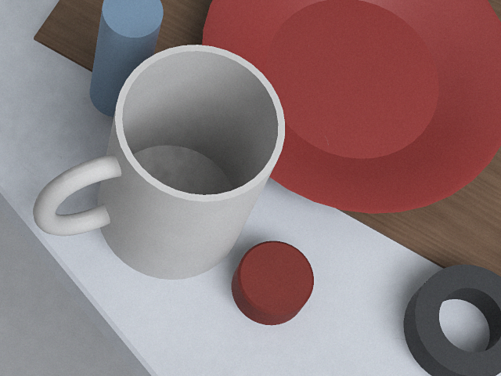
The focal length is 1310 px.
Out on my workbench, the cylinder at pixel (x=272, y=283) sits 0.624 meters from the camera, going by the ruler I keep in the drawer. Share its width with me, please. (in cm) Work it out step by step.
Depth ≈ 62.4 cm (your figure)
Endpoints: (239, 263), (305, 303)
Size in pixels = √((305 − 239)² + (303 − 263)²) = 77 px
True size = depth × size in pixels ÷ focal length = 62.4 × 77 ÷ 1310 = 3.7 cm
